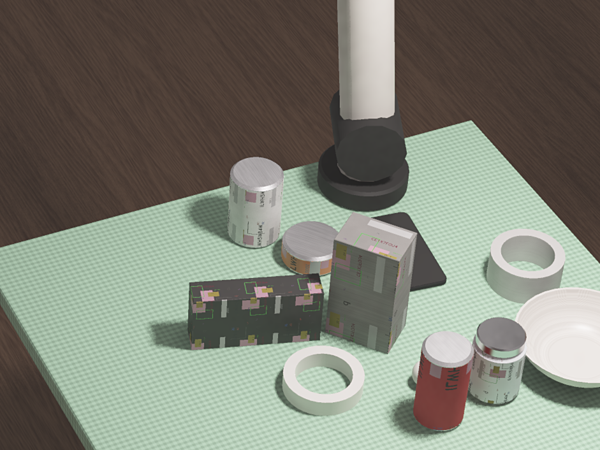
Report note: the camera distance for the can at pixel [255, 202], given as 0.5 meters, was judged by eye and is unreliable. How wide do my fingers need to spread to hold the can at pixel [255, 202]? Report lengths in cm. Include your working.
Depth ≈ 289.9 cm
Opposite edges: (229, 201), (281, 203)
Size in the image = √((281 − 229)² + (203 − 201)²) = 52 px
Focal length ≈ 2100 px
Real size = depth × size in the image / focal length = 289.9 × 52 / 2100 = 7.2 cm
